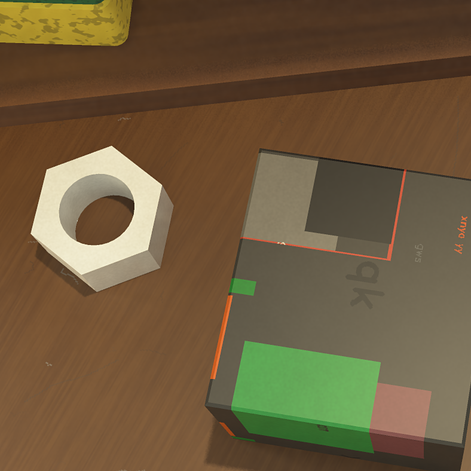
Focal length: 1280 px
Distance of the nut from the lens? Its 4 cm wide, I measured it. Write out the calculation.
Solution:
Actual span = 4.0 cm (your figure)
Opposite edges: (46, 170), (161, 264)
Span in the image = sqrt((161 - 46)**2 + (264 - 170)**2) = 149 px
Distance = focal length * actual span / span in the image = 1280 * 4.0 / 149 = 34.4 cm
